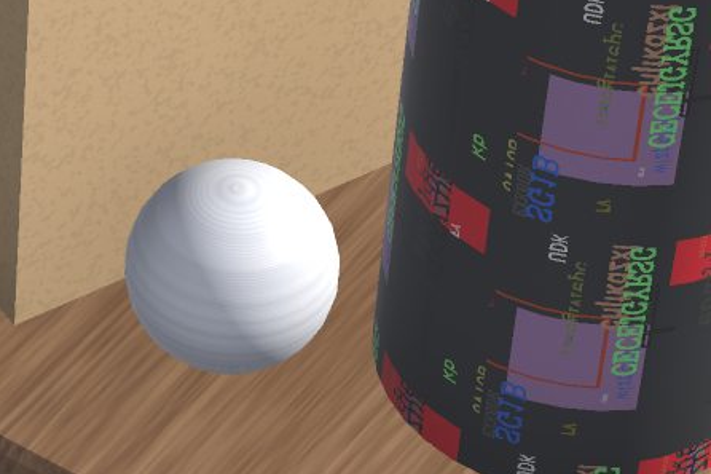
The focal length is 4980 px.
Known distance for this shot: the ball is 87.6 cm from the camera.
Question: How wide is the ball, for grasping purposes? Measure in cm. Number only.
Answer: 3.8

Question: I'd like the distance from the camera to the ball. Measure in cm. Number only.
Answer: 87.6

